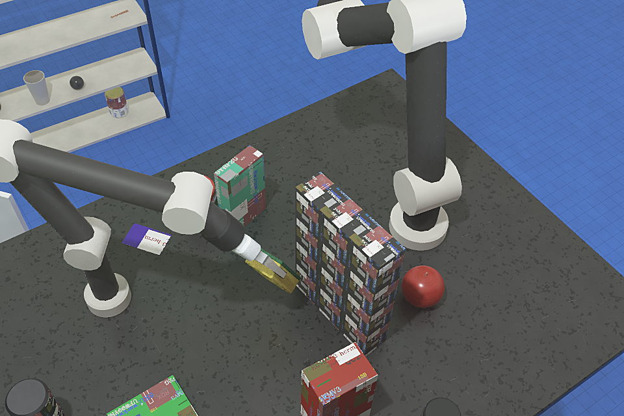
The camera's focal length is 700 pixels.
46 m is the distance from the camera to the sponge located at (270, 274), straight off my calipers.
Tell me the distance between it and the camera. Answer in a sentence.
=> I think there's been a mix-up: it looks like 46in, not 46 m.
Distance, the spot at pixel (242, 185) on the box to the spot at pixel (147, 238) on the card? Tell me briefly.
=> Approximately 9.4in.
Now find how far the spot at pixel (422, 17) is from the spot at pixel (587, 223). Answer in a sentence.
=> It's about 66.3in.
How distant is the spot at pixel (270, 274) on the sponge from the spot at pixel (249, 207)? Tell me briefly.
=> 11.3in or so.
